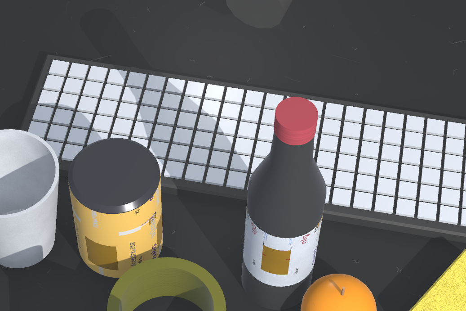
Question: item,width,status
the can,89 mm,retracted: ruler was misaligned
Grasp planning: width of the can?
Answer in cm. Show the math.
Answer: Distance ≈ 92.4 cm
Endpoints: (73, 214), (161, 200)
Apparent size = √((161 − 73)² + (214 − 200)²) = 89 px
Focal length ≈ 1140 px
Real size = distance × apparent size / focal length = 92.4 × 89 / 1140 = 7.2 cm
